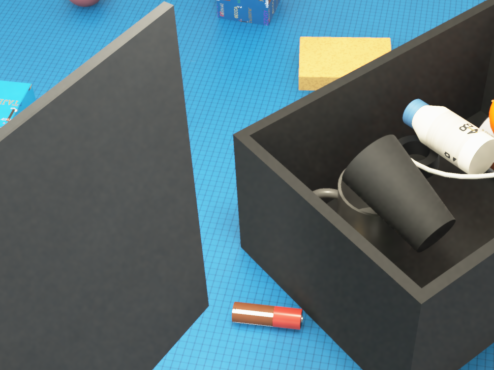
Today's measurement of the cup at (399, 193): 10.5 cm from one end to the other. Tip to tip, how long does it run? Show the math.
True span ≈ 10.5 cm (as stated)
There's nothing to calculate: the length is 10.5 cm.
